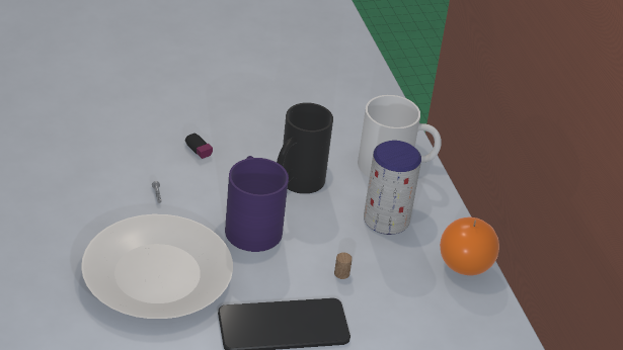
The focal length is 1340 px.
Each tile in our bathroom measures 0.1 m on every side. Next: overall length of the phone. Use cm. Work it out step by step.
Distance ≈ 169.9 cm
Edge pixels: (221, 329), (345, 320)
Size in pixels = √((345 - 221)² + (329 - 320)²) = 124 px
Physical size = distance × size in pixels / focal length = 169.9 × 124 / 1340 = 15.7 cm
